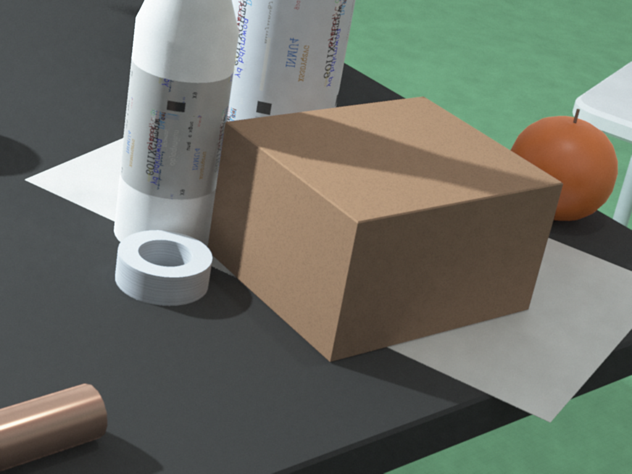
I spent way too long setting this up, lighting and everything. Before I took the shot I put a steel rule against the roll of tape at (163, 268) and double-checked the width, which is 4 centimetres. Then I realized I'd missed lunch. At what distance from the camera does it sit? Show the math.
True size ≈ 4.0 cm (your figure)
Endpoints: (117, 261), (209, 274)
Apparent size = sqrt((209 - 117)^2 + (274 - 261)^2) = 93 px
Focal length ≈ 1330 px
Distance from the camera = focal length * true size / apparent size = 1330 * 4.0 / 93 = 57.2 cm
